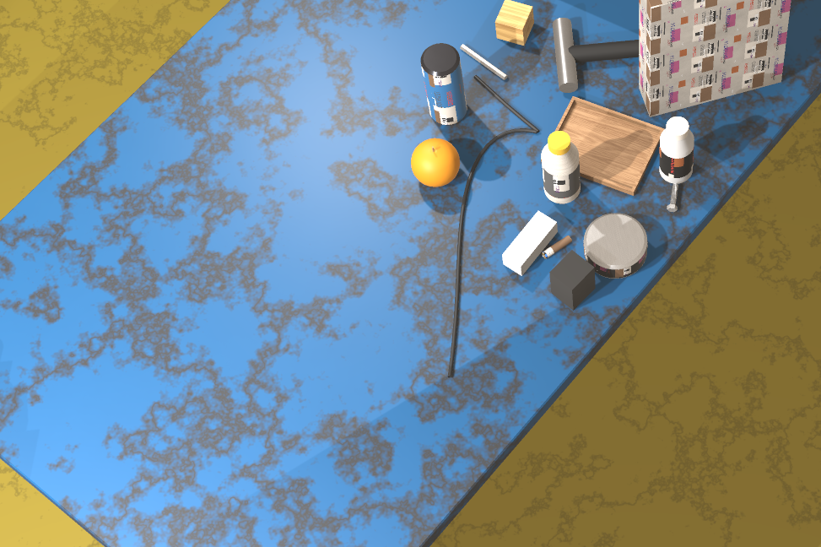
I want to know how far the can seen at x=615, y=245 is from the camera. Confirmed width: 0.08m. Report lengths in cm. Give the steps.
Physical size ≈ 8.0 cm (given)
Edges: (584, 245), (646, 245)
Size in the image = 646 - 584 = 62 px
Focal length ≈ 1950 px
Distance from the camera = focal length * physical size / size in the image = 1950 * 8.0 / 62 = 251.6 cm
